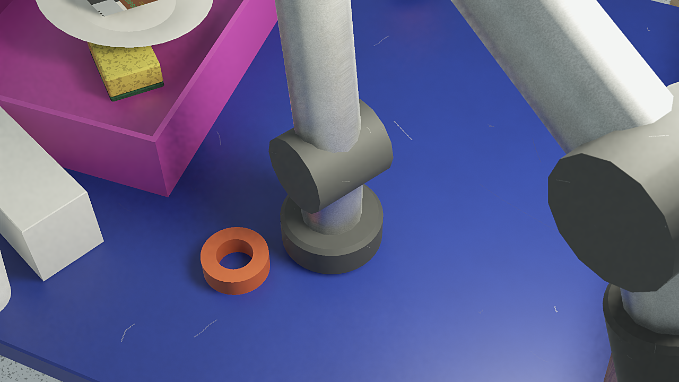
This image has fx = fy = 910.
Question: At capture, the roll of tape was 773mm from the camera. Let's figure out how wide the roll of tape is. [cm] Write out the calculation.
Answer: Depth = 77.3 cm (your figure)
Endpoints: (202, 265), (269, 256)
Apparent span = √((269 − 202)² + (265 − 256)²) = 68 px
True span = depth × apparent span / focal length = 77.3 × 68 / 910 = 5.8 cm
